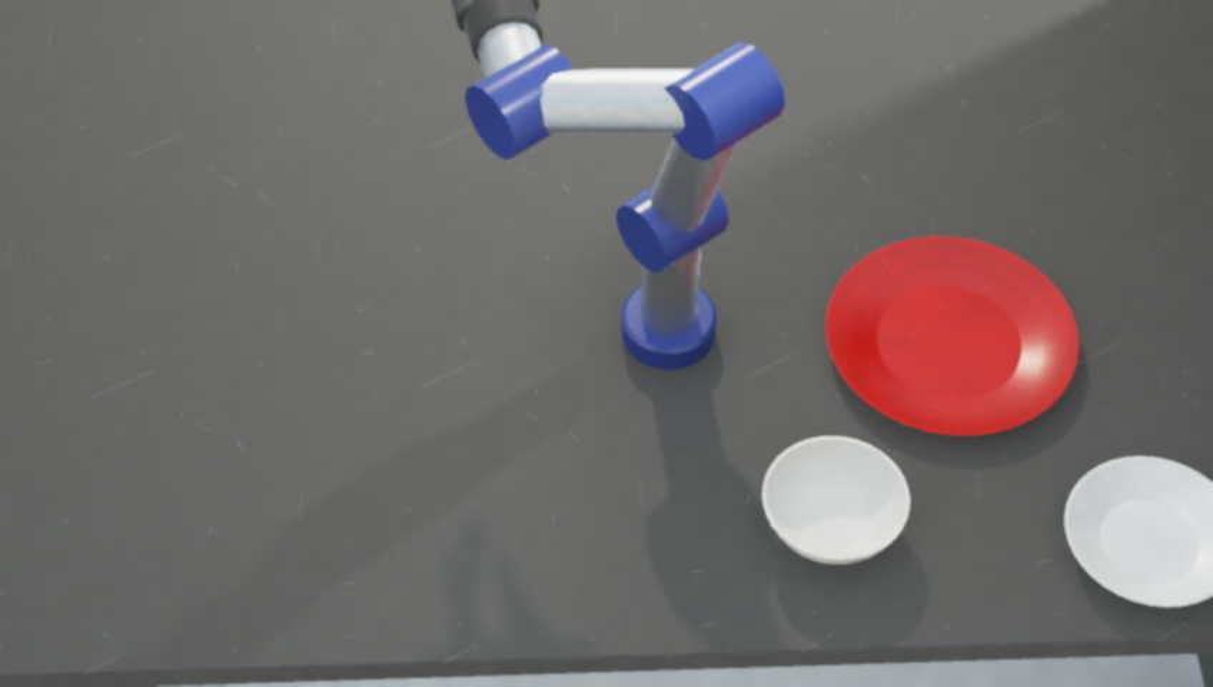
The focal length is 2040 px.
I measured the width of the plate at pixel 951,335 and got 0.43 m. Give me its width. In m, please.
0.43 m
